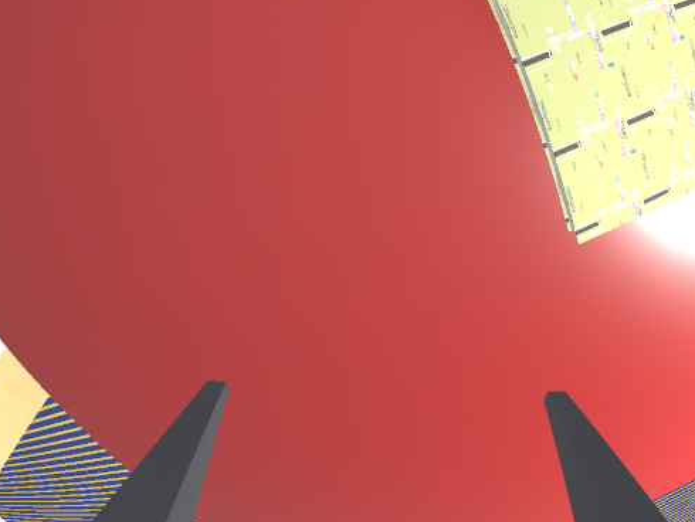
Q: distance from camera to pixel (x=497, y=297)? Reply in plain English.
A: The depth is 11.2 inches.
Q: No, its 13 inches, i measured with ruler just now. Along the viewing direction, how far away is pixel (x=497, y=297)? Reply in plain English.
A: 13 inches from the camera.
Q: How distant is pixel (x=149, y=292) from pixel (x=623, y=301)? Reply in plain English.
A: Straight line: 15.3 inches.
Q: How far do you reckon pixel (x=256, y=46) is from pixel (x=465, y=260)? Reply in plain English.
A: It comes to 7.9 inches.
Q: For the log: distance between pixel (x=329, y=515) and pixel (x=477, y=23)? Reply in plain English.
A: I get 21.3 inches.
